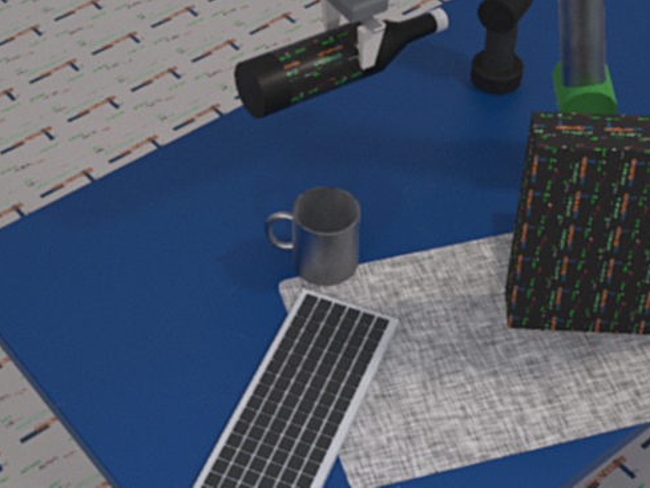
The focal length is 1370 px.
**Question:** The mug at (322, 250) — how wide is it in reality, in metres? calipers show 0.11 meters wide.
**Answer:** 0.11 meters

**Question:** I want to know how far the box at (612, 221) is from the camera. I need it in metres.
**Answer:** about 1.63 meters

